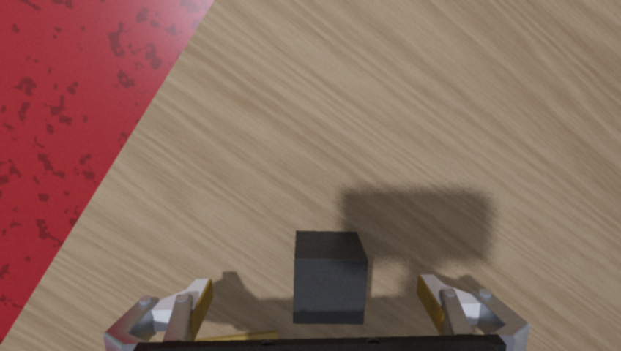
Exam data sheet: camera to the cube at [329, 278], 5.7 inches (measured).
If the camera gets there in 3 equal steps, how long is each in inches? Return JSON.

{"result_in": 1.9}

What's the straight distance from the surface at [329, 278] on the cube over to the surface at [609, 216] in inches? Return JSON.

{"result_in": 6.2}

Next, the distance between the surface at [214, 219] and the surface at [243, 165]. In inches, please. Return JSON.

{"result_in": 1.3}

